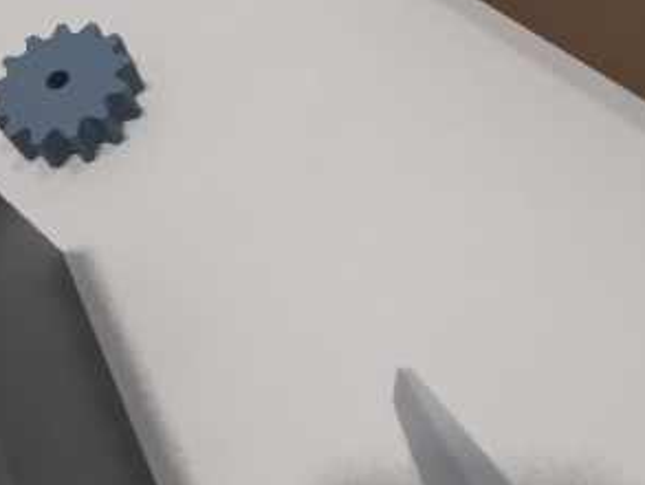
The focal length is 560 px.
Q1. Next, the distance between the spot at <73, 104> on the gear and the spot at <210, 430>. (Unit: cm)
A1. 11 cm.

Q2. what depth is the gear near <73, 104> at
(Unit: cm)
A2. 17 cm.

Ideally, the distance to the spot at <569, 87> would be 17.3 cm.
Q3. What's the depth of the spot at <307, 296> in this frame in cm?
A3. 15.3 cm.

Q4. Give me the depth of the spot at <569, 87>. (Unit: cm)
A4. 18 cm.

